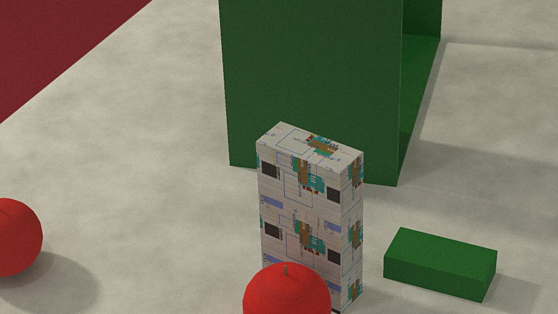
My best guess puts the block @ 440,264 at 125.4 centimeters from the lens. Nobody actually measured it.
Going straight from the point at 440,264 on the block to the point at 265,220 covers 16.8 centimeters.
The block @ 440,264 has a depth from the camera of 113.9 centimeters.
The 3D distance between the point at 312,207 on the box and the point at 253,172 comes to 24.5 centimeters.
